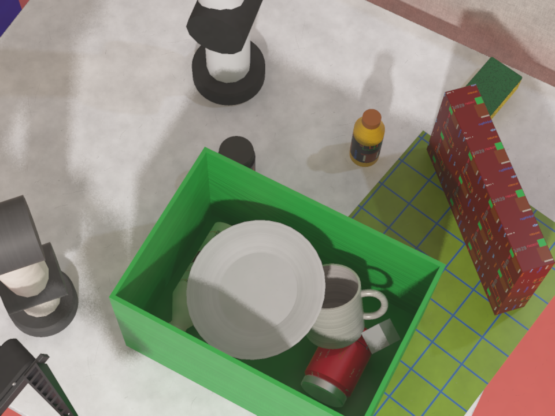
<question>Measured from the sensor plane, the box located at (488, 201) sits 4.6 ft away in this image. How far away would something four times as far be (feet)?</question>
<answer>18.4 ft</answer>
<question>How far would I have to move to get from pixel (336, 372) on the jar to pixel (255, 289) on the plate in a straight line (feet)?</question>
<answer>0.5 ft</answer>
